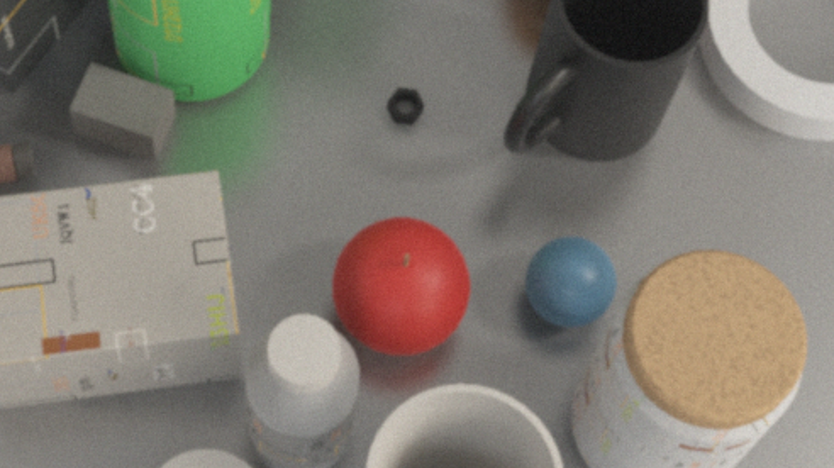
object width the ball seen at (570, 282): 41 millimetres.
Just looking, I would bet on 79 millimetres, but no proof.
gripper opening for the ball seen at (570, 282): 41 millimetres.
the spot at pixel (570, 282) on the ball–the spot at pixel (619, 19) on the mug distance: 149 millimetres.
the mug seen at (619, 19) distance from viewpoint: 939 millimetres.
